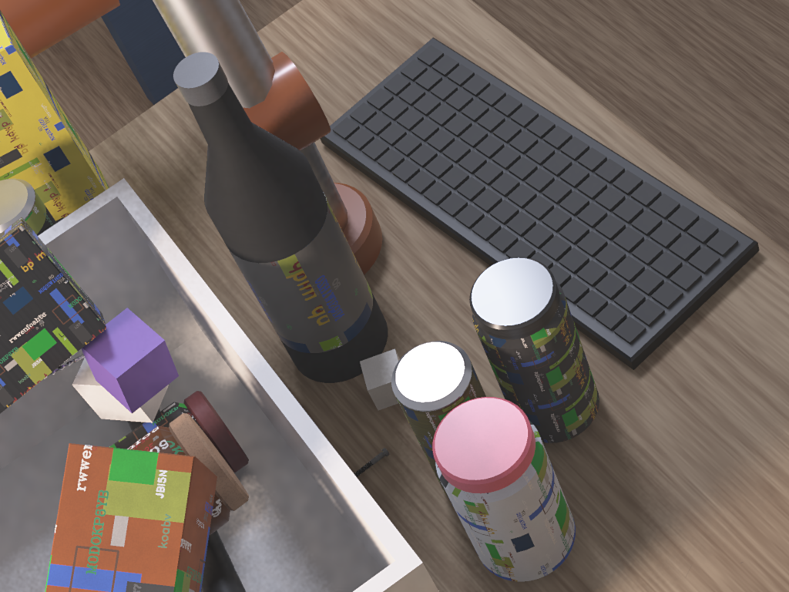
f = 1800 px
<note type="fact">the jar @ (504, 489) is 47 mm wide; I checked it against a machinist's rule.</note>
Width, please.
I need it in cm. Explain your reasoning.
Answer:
Real size ≈ 4.7 cm, as given
There's nothing to calculate: the width is 4.7 cm.
